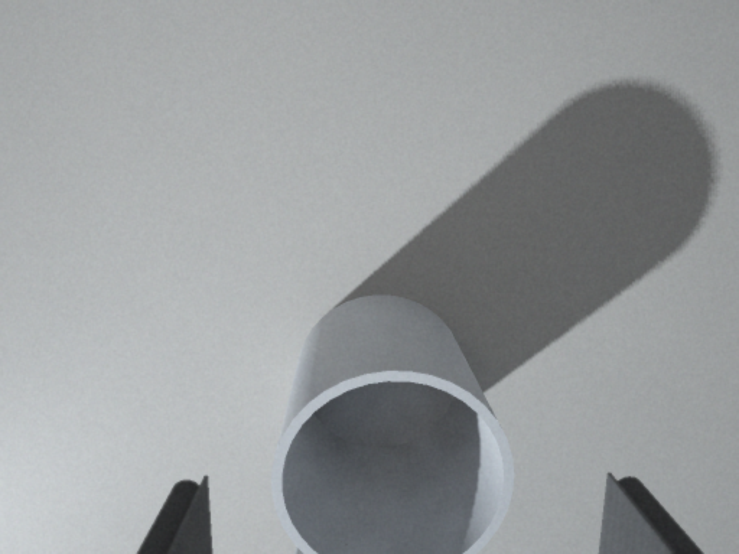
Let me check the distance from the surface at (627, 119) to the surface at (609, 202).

It comes to 3.2cm.

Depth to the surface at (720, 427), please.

Depth: 24.5cm.

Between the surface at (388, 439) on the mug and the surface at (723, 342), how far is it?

I'd say 14.7cm.

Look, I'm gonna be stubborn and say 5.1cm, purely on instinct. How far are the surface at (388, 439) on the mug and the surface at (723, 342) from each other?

Close to 14.7cm.

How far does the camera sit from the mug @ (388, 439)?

About 23.6cm from the camera.

